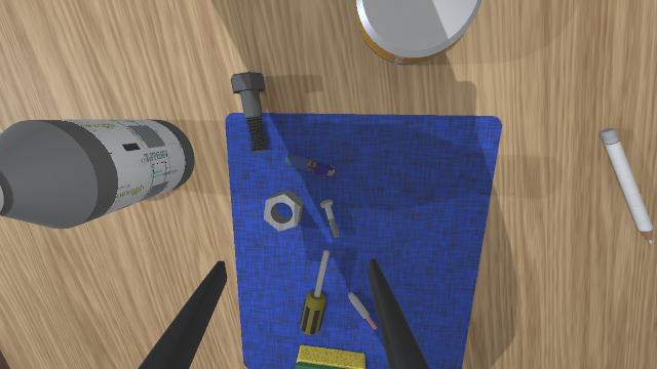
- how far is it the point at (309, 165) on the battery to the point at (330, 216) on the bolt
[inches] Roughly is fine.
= 2
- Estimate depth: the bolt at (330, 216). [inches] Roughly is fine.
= 10
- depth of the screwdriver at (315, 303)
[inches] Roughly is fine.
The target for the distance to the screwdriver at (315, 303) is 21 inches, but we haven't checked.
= 10
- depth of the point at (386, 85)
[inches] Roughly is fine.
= 9
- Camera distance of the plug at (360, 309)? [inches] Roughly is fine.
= 11
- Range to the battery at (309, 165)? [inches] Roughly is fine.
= 9
